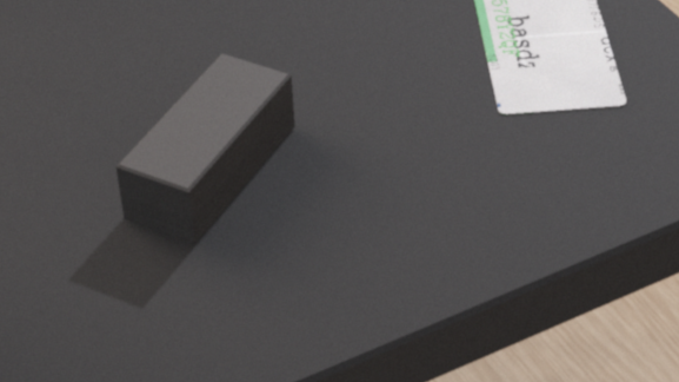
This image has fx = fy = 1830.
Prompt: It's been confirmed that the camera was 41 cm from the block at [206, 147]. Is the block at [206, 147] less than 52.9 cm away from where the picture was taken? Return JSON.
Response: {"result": true}

